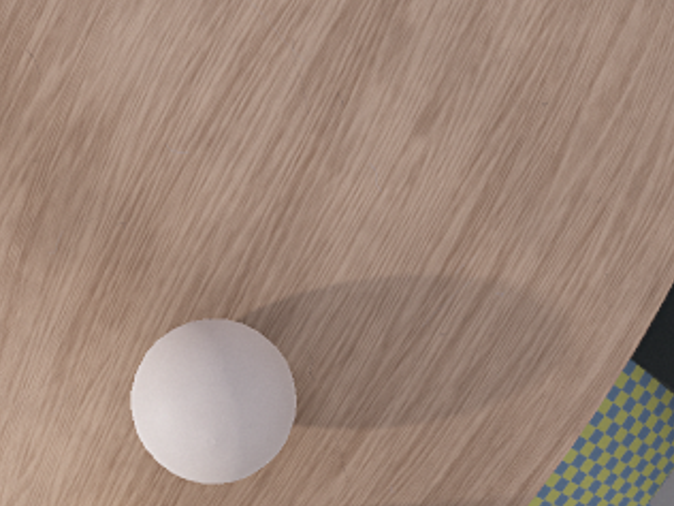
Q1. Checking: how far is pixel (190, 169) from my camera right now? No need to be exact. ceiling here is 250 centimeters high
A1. About 25 centimeters

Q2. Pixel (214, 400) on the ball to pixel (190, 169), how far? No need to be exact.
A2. About 11 centimeters

